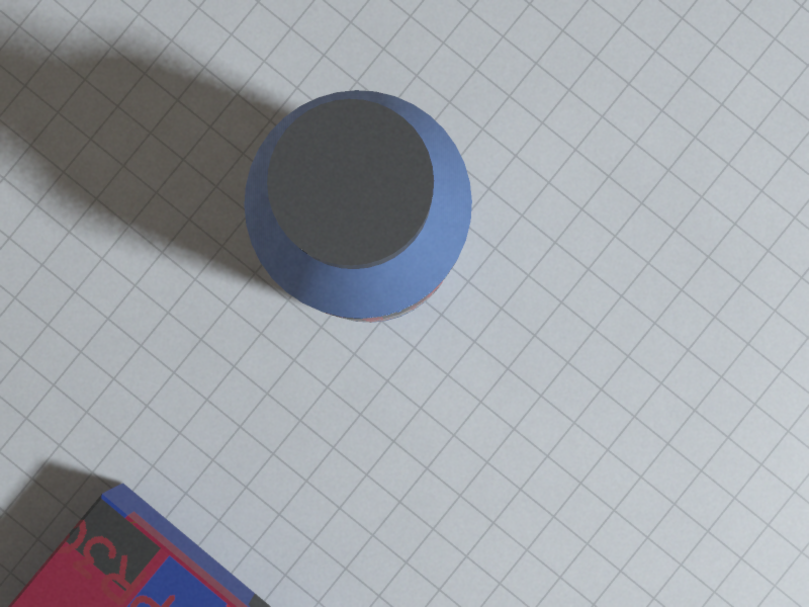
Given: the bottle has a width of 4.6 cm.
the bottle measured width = 4.6 cm
